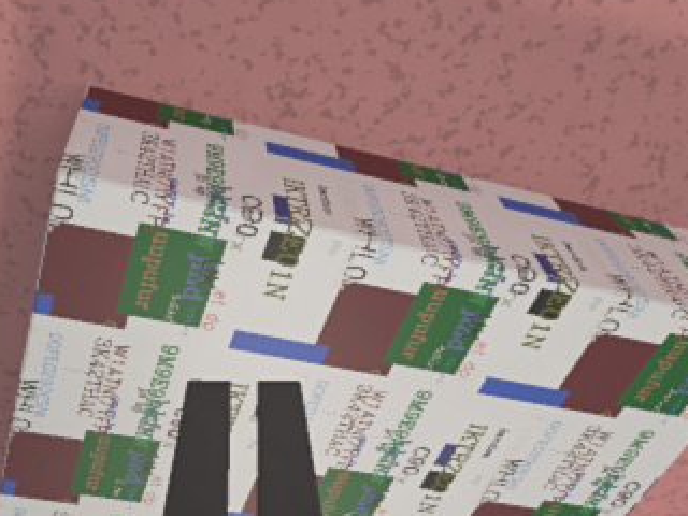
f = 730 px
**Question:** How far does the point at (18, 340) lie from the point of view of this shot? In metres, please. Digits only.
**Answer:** 0.271

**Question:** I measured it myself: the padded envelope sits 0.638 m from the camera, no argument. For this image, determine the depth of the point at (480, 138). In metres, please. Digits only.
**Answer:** 0.248

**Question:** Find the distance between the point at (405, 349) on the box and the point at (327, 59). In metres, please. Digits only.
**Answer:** 0.091

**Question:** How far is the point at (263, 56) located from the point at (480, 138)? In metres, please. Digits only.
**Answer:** 0.078

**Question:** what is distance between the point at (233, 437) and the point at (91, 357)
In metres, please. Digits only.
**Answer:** 0.055

